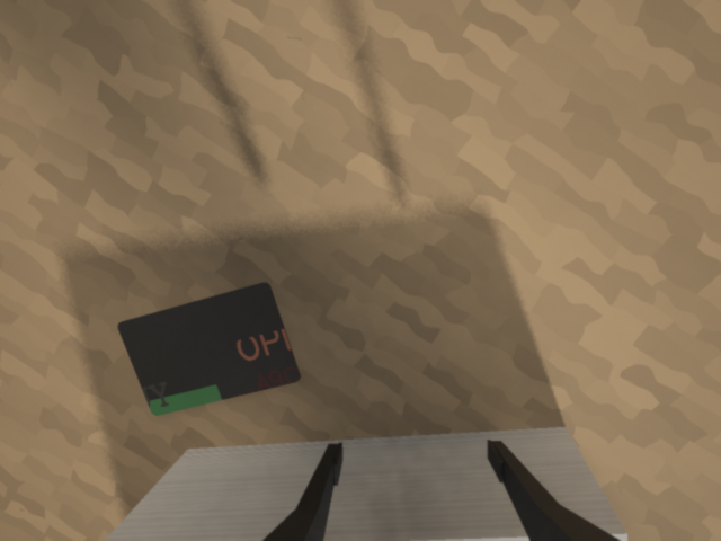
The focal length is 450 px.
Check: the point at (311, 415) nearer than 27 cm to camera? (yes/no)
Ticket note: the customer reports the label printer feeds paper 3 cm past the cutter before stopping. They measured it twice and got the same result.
Yes

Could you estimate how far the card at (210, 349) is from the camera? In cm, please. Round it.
23

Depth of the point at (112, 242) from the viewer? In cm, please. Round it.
23

